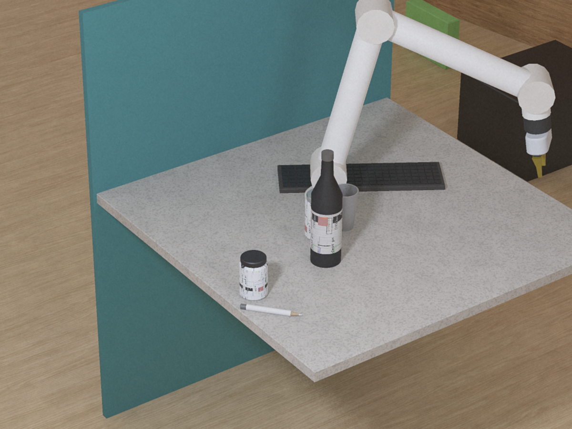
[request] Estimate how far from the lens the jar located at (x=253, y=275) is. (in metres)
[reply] It's 4.18 m away.
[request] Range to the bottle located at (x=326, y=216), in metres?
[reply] Its depth is about 4.27 m.
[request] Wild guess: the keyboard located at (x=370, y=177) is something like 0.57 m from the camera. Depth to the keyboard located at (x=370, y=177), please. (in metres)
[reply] Close to 4.7 m.
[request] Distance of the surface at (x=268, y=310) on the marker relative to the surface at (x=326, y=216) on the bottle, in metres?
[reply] The distance is about 0.28 m.
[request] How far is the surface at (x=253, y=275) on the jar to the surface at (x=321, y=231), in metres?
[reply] ~0.22 m
